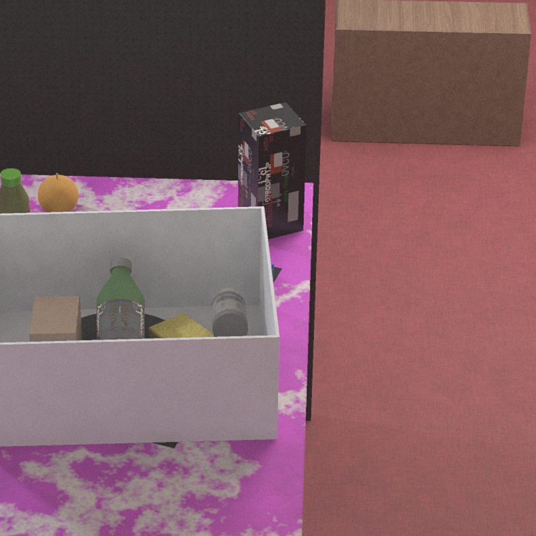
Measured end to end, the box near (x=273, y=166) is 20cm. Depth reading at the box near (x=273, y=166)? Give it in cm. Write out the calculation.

Real size = 20.0 cm (from the question)
Opposite edges: (272, 105), (272, 237)
Size in the image = 237 - 105 = 132 px
Focal length: about 2150 px
Distance = focal length * real size / size in the image = 2150 * 20.0 / 132 = 325.8 cm
